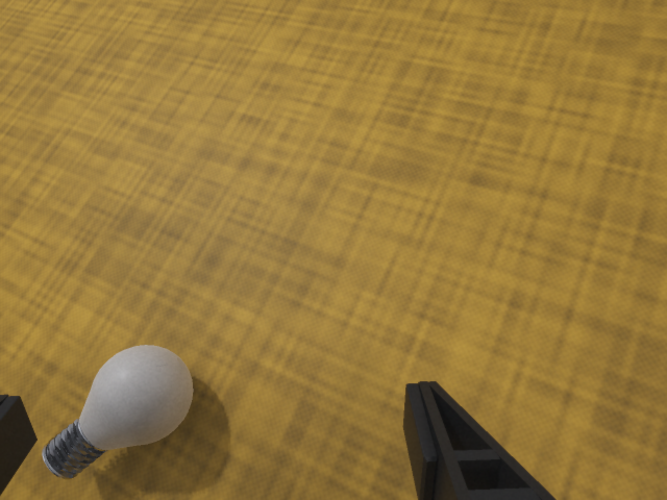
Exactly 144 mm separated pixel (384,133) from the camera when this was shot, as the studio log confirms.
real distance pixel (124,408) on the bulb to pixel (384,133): 101 mm
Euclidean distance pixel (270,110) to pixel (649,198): 112 mm
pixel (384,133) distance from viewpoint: 144 mm
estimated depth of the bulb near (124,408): 102 mm
